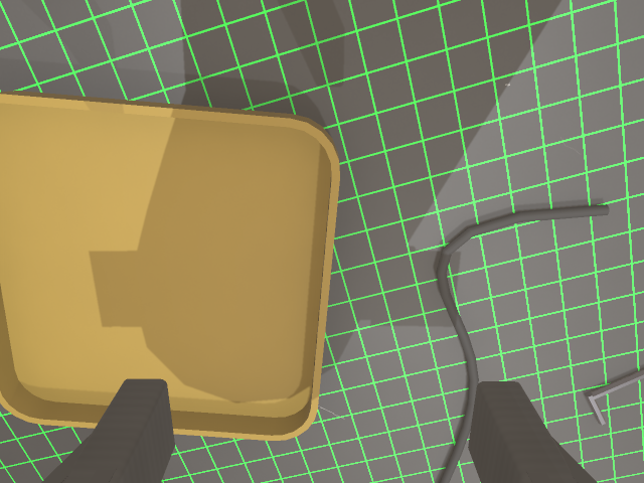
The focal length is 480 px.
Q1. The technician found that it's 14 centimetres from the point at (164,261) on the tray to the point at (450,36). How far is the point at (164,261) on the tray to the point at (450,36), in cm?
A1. 14

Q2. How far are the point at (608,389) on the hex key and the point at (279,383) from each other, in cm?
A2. 15

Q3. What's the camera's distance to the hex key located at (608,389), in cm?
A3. 22

